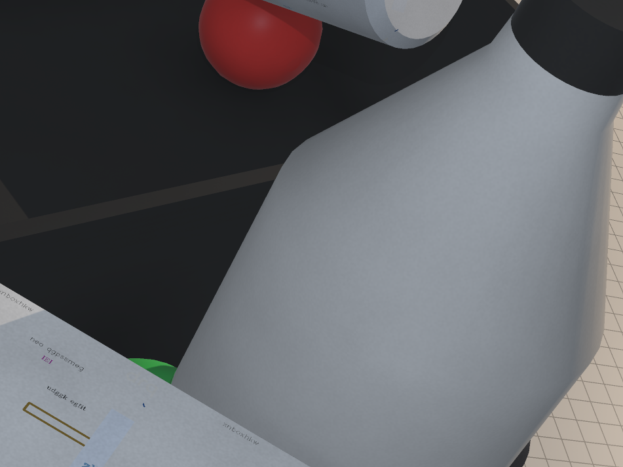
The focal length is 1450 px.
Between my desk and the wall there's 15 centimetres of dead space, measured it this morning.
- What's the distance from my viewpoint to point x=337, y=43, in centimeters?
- Around 79.8cm.
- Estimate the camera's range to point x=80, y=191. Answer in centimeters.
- Around 66.5cm.
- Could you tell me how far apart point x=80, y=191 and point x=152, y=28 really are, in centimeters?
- Around 15cm.
